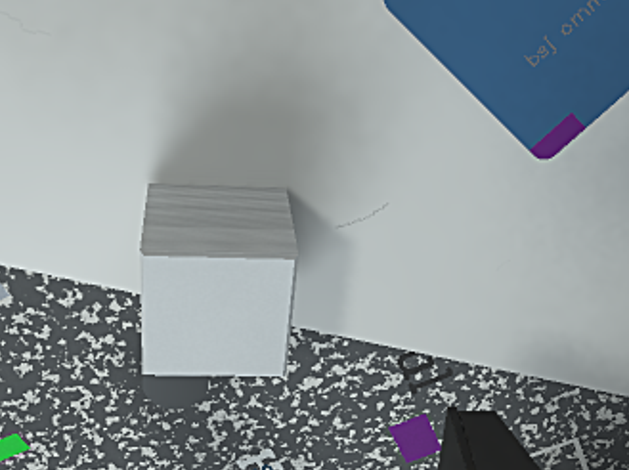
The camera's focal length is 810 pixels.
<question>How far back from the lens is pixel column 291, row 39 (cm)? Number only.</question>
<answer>16.6</answer>
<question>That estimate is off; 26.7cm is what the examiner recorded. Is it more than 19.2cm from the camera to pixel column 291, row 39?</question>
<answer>Yes.</answer>
